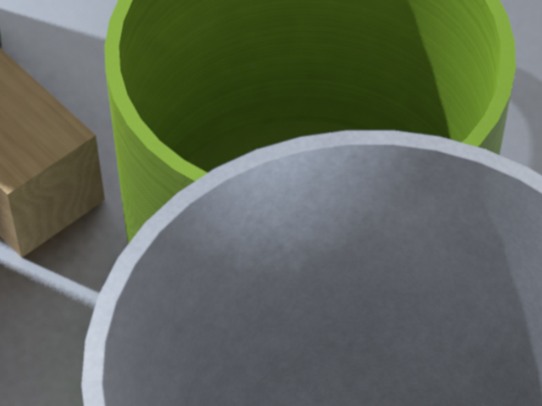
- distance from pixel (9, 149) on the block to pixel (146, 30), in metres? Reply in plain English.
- The 3D distance between pixel (9, 149) on the block and pixel (146, 30) comes to 0.051m.
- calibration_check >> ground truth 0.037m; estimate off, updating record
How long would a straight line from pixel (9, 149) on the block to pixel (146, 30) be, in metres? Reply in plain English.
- As the crow flies, pixel (9, 149) on the block to pixel (146, 30) is 0.037m.
